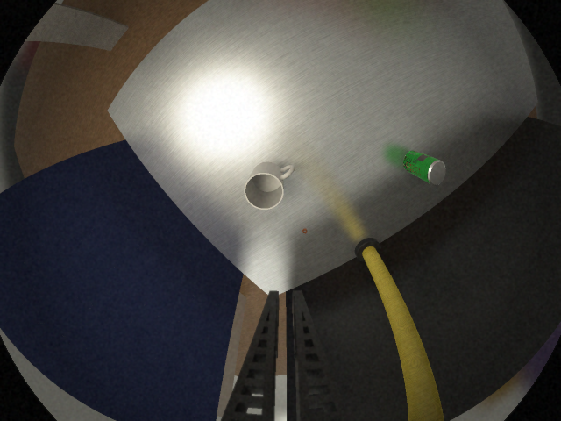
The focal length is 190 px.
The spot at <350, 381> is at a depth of 363 mm.
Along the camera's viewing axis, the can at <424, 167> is 359 mm out.
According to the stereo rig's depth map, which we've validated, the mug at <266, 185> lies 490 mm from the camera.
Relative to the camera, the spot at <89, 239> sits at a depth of 360 mm.
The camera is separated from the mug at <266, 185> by 490 mm.
